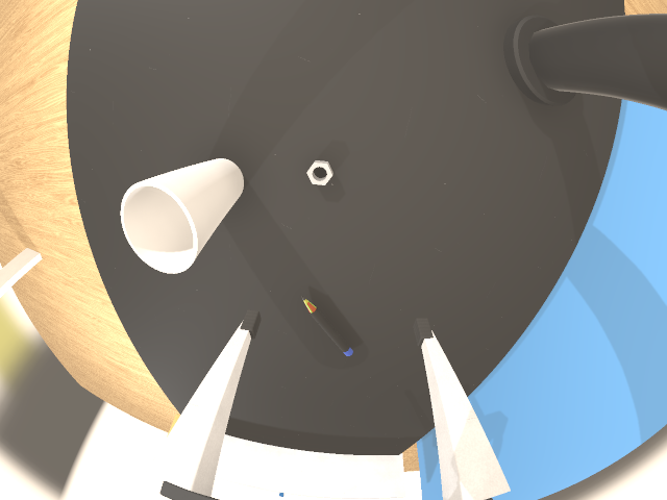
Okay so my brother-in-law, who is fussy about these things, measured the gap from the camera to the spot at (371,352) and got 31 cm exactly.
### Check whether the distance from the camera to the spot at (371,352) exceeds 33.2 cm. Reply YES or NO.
NO

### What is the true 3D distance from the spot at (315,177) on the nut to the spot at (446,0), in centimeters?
18.5 cm

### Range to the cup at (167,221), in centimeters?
16.2 cm

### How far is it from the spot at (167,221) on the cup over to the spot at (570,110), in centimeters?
36.1 cm

